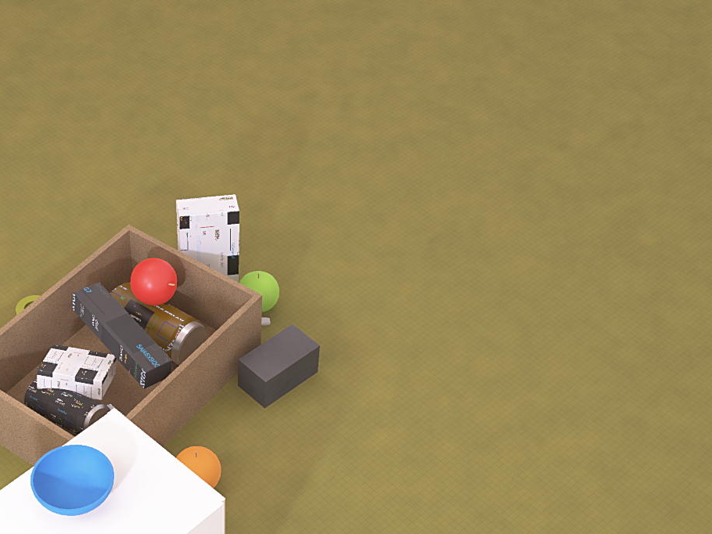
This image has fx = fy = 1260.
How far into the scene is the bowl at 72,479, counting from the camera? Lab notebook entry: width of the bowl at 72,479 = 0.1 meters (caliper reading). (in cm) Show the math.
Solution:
Real size ≈ 10.0 cm, as given
Endpoints: (30, 480), (113, 480)
Apparent size = 113 − 30 = 83 px
Distance = focal length × real size / apparent size = 1260 × 10.0 / 83 = 151.8 cm
